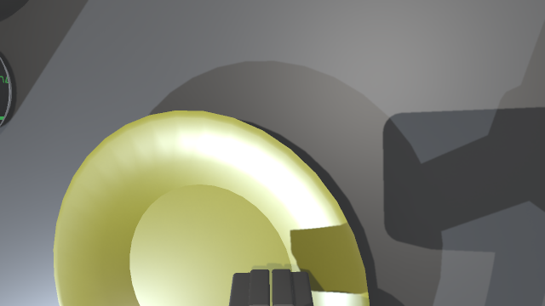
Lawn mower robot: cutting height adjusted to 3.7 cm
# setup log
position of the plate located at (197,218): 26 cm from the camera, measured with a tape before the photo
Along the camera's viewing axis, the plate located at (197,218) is 26 cm out.
